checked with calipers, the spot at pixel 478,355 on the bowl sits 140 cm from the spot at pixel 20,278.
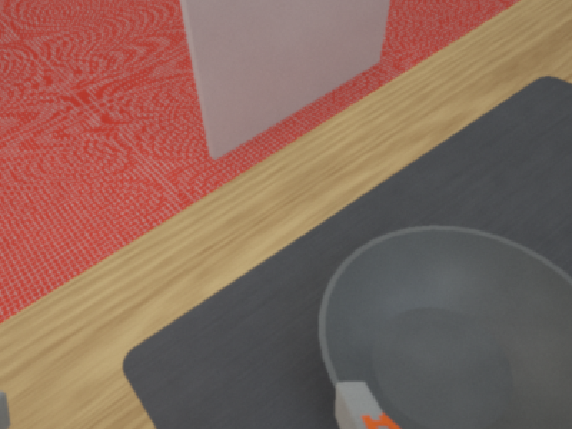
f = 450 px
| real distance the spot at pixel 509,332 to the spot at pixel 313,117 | 157 cm |
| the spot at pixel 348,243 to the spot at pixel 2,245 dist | 146 cm |
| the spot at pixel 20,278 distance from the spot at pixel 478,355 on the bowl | 140 cm |
